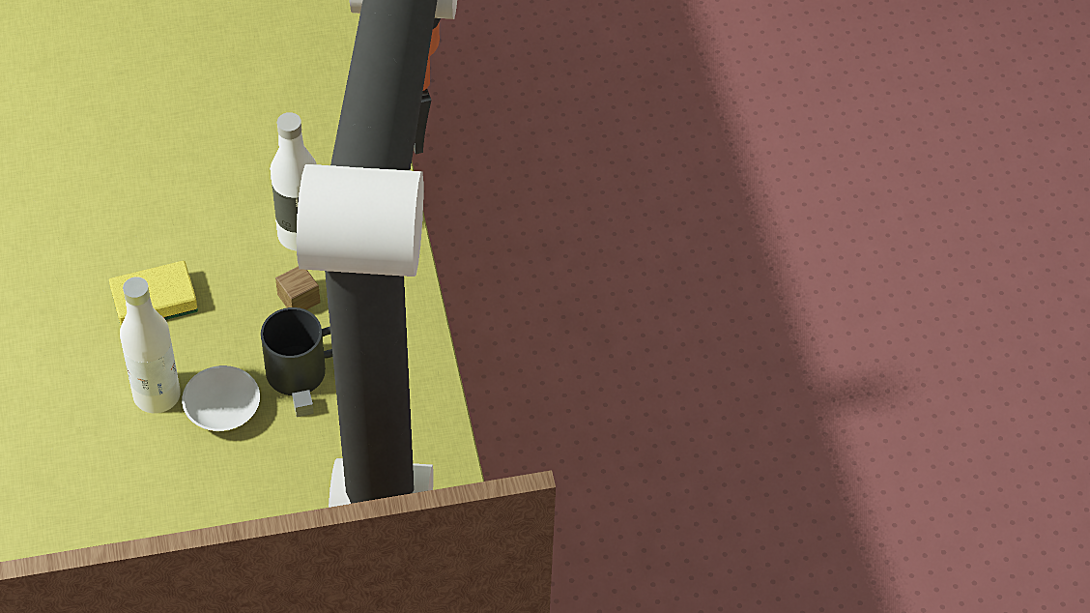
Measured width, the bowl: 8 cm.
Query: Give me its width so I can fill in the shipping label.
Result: 8 cm
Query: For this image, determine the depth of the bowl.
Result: 254 cm
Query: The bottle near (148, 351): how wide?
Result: 5 cm
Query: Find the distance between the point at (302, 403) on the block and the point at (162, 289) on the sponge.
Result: 21 cm
